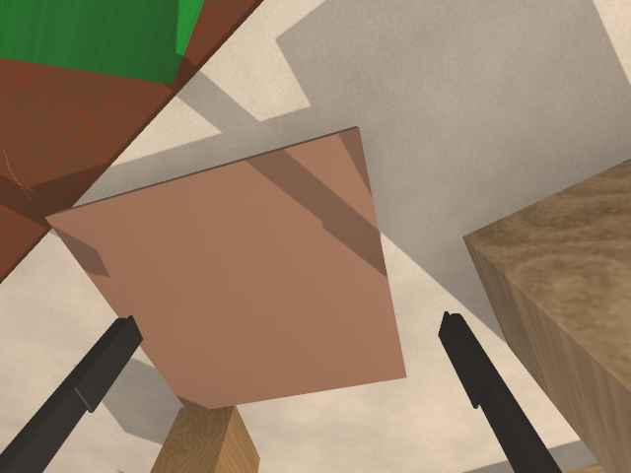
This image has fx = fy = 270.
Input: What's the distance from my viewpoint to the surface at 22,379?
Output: 13.9 cm
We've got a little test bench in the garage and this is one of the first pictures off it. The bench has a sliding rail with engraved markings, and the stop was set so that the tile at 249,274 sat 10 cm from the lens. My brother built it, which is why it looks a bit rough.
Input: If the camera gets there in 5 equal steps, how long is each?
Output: 2 cm
